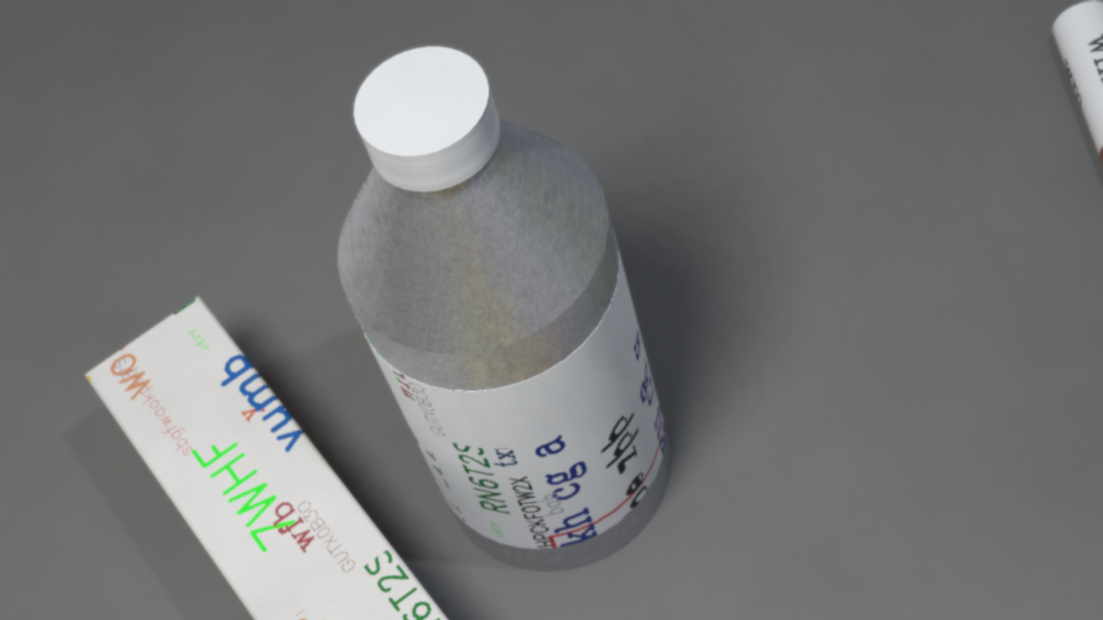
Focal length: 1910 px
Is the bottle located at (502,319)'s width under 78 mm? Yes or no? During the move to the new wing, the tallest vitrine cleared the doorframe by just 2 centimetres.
yes
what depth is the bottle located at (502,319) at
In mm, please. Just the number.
436
